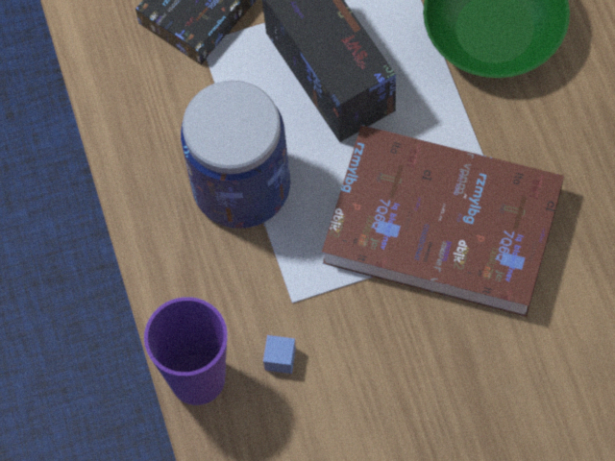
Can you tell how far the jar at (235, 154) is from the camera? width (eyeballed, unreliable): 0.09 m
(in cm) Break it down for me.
Physical size: about 8.6 cm
Edges: (185, 161), (286, 147)
Size in the image = sqrt((286 - 185)^2 + (161 - 147)^2) = 102 px
Focal length: about 2120 px
Depth = focal length * physical size / size in the image = 2120 * 8.6 / 102 = 178.7 cm
